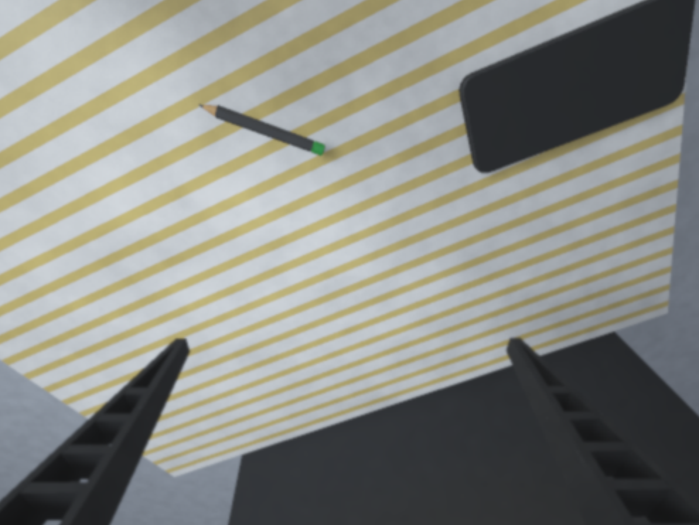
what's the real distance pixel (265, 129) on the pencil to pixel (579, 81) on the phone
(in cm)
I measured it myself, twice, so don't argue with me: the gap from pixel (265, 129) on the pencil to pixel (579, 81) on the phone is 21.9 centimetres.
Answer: 21.9 centimetres, as you mentioned.
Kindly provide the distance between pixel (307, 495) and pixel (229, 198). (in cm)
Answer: I get 48.4 centimetres.
